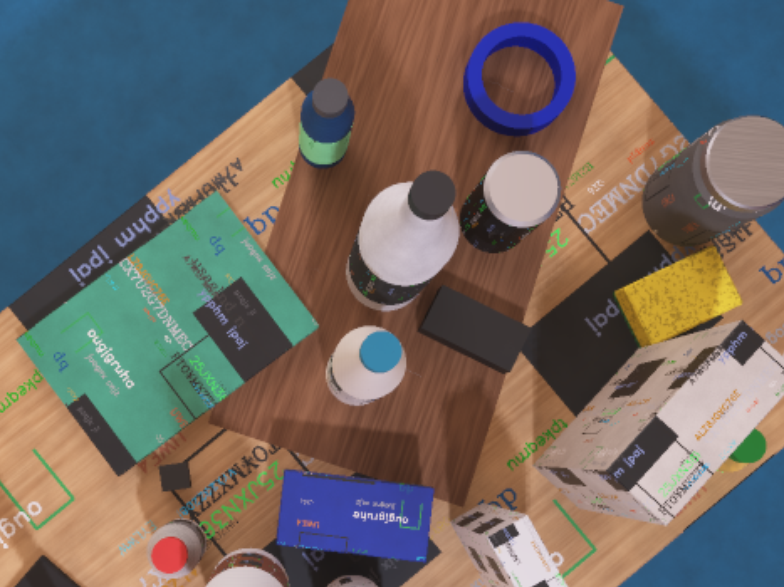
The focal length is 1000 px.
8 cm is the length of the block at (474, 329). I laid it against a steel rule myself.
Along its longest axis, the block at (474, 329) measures 8 cm.
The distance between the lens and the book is 81 cm.
